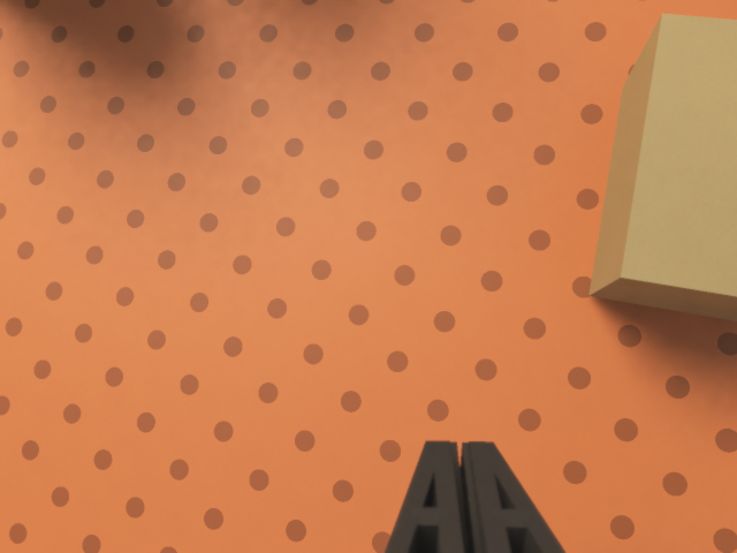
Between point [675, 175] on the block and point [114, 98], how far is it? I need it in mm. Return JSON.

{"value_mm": 180}

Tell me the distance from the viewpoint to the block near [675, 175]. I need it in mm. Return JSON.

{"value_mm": 142}

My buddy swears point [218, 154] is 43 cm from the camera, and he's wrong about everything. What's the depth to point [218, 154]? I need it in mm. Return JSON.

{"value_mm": 208}

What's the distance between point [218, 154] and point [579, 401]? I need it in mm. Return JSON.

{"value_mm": 137}

